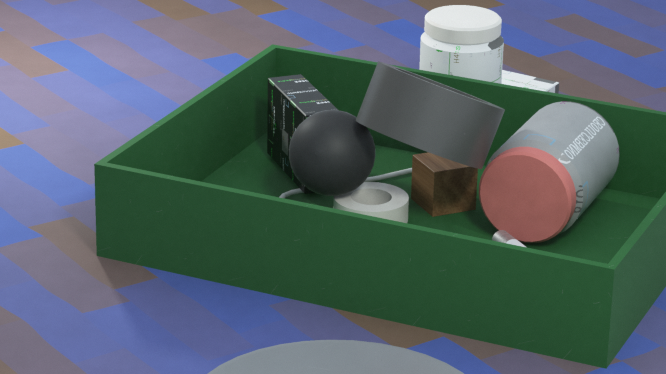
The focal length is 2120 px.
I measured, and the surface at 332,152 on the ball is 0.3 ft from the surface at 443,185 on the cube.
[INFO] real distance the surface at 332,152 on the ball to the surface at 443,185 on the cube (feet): 0.3
